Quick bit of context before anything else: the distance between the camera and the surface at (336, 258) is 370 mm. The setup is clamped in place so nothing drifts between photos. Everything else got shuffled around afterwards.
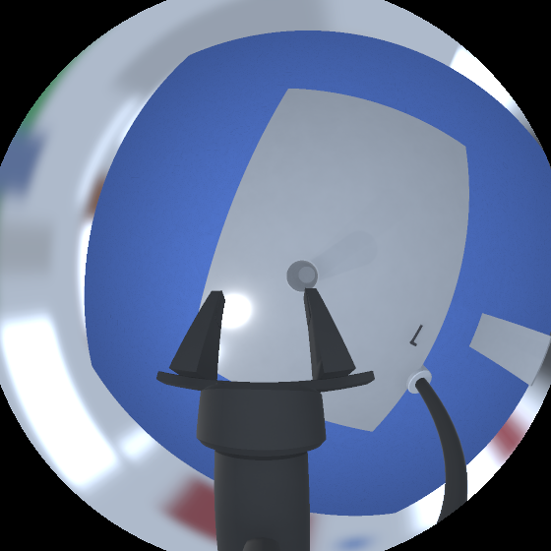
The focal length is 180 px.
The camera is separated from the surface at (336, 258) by 370 mm.
